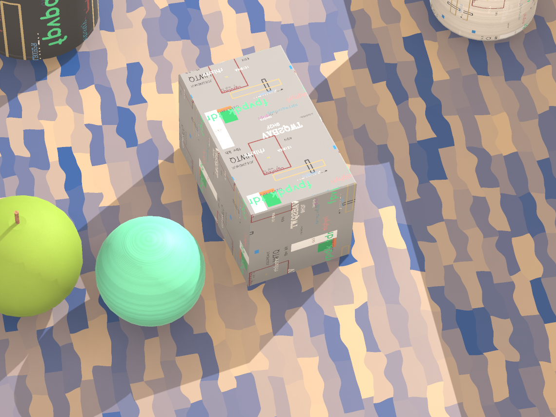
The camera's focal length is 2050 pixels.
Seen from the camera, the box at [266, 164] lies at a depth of 124 cm.
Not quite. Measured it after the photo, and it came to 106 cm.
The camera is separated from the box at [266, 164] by 106 cm.
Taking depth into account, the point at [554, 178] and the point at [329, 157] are 15 cm apart.
